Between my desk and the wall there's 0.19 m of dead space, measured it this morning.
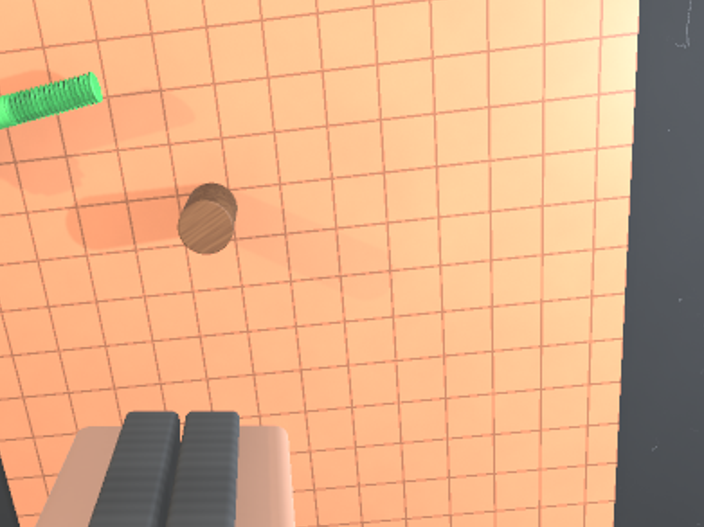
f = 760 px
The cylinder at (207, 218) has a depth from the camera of 0.369 m.
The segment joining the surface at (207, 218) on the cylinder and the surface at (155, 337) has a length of 0.1 m.
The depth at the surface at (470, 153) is 0.415 m.
